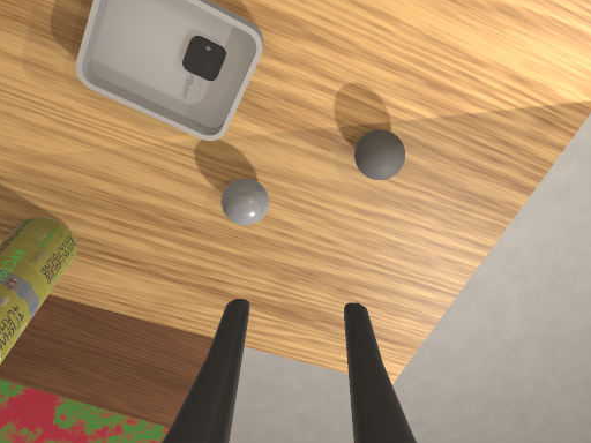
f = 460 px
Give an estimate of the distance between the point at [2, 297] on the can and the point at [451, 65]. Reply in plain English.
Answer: The distance is about 36.5 centimetres.
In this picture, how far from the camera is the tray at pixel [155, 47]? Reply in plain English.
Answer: About 33.2 centimetres from the camera.
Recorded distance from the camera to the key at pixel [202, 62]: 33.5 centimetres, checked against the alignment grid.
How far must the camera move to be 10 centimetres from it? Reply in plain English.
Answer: It works out to 23.5 centimetres.
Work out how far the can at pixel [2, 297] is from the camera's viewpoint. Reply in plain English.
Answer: 32.9 centimetres from the camera.
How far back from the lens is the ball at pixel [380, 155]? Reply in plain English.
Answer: That's 34.1 centimetres.
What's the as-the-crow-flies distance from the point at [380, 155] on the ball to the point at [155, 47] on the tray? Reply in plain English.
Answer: Straight line: 18.3 centimetres.
